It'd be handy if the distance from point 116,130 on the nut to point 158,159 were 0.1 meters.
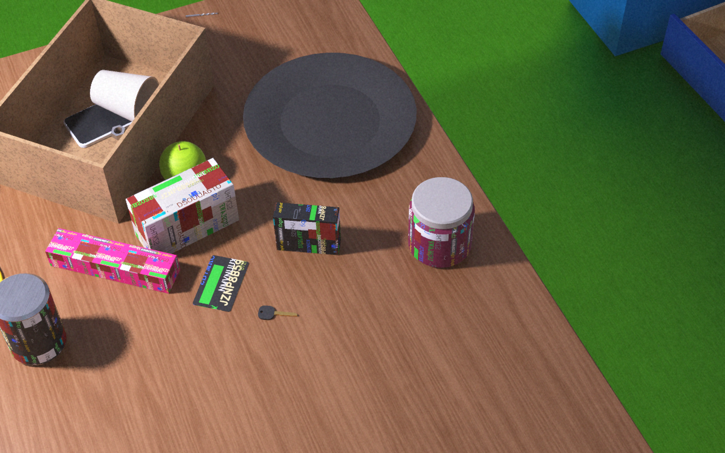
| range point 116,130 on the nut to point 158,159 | 0.09 meters |
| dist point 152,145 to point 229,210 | 0.16 meters |
